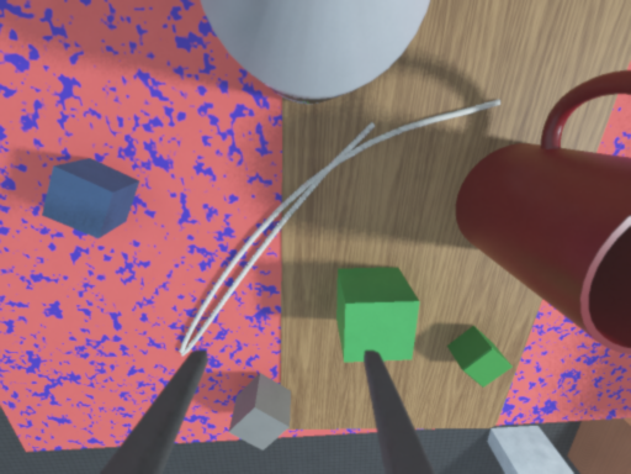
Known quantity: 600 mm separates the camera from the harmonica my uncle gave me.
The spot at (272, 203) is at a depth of 218 mm.
